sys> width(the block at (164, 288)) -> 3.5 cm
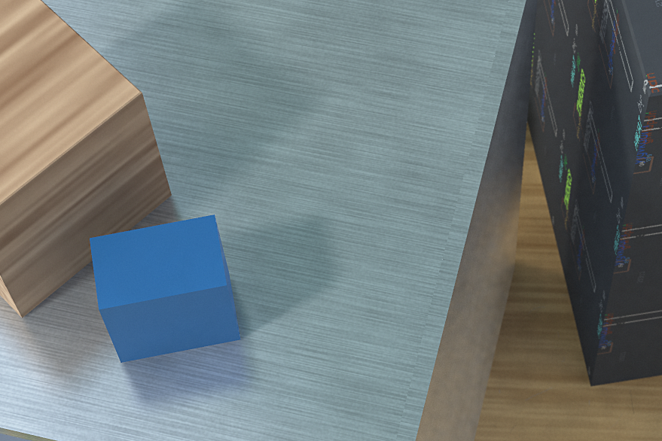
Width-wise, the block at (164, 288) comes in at 3.5 cm.
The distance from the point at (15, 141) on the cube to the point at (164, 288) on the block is 5.5 cm.
